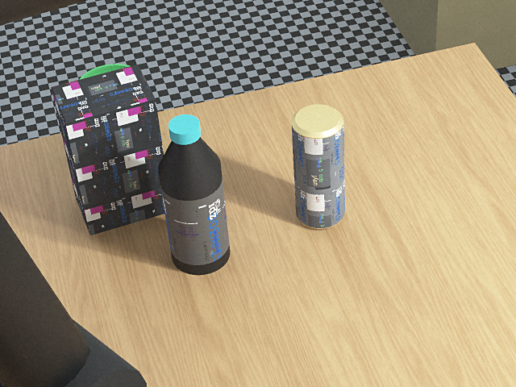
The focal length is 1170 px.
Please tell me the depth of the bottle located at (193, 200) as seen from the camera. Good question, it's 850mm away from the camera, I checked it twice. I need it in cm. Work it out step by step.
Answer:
Depth ≈ 85.0 cm, as given
So the depth is 85.0 cm.
